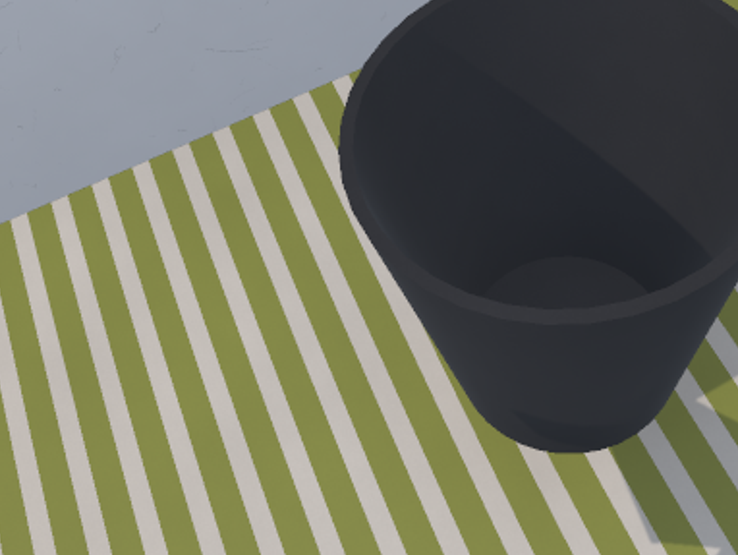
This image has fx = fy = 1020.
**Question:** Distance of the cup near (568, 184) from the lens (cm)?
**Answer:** around 27.3 centimetres

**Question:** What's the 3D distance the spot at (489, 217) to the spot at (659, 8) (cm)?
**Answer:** around 7.8 centimetres

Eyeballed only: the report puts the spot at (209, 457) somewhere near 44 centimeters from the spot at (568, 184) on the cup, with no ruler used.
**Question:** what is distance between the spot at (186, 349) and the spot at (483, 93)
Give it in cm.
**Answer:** around 12.5 centimetres

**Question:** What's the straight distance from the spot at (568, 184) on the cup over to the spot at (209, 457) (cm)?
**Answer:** around 12.6 centimetres

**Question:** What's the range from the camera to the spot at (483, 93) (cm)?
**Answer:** around 24.3 centimetres

